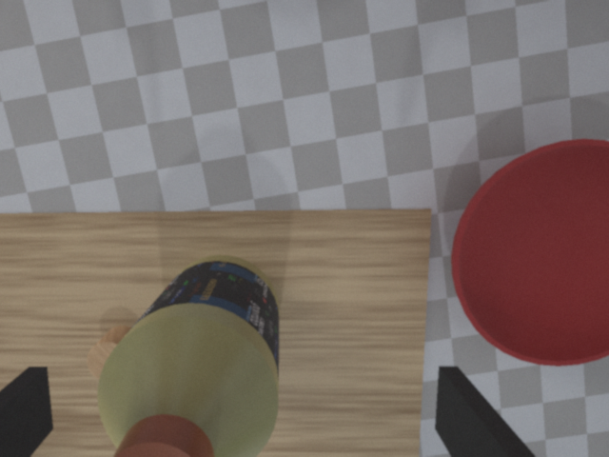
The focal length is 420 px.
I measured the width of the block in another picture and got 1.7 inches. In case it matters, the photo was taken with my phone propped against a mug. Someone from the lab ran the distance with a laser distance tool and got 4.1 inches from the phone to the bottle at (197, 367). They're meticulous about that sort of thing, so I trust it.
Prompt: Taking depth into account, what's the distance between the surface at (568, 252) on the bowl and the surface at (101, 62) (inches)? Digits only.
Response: 8.4

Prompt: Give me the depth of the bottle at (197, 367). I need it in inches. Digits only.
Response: 4.1

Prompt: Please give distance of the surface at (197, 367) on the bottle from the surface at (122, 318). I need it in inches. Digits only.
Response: 3.9

